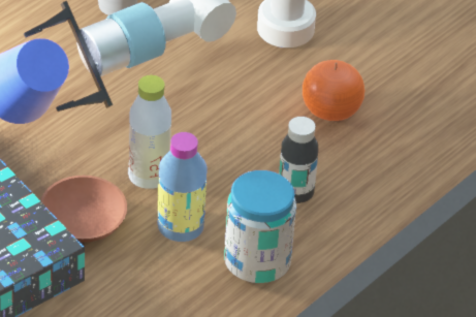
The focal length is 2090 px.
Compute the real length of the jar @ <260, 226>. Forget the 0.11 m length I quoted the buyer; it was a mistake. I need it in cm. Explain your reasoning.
Depth ≈ 232.2 cm
Endpoints: (257, 282), (264, 171)
Size in pixels = √((264 - 257)² + (282 - 171)²) = 111 px
Actual size = depth · size in pixels / focal length = 232.2 · 111 / 2090 = 12.3 cm
